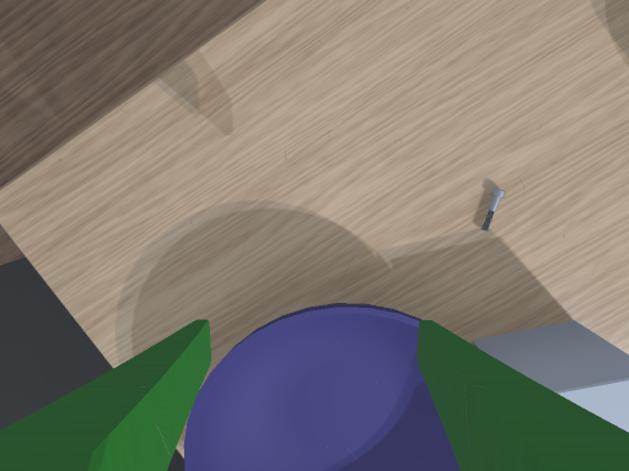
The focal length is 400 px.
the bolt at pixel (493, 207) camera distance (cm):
20
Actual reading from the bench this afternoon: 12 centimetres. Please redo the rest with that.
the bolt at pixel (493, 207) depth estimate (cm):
12
